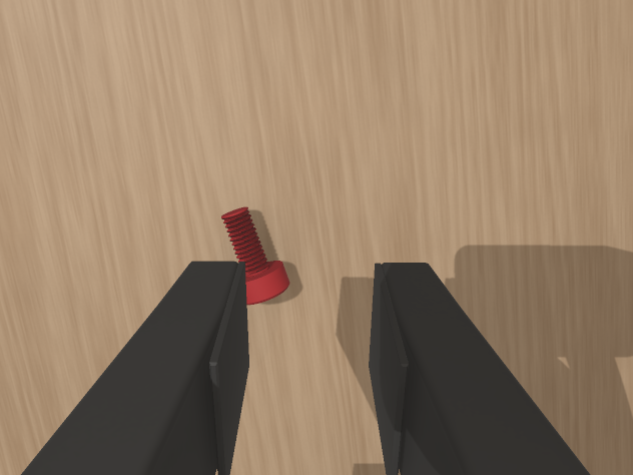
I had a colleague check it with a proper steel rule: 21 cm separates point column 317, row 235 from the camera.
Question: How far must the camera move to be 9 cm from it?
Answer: 12 cm

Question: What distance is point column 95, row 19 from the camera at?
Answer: 19 cm

